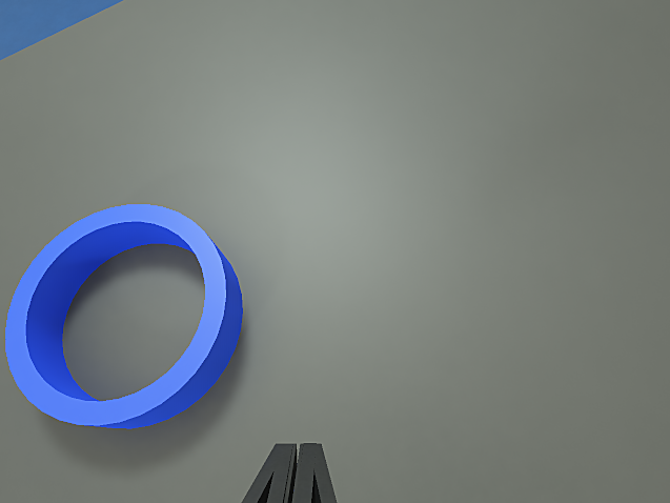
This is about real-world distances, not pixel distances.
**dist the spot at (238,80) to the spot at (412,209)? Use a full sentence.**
Taking depth into account, the spot at (238,80) and the spot at (412,209) are 5 in apart.

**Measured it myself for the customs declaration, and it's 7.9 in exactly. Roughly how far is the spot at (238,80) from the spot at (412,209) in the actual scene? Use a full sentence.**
Measured in 3D, the distance from the spot at (238,80) to the spot at (412,209) is 7.9 in.

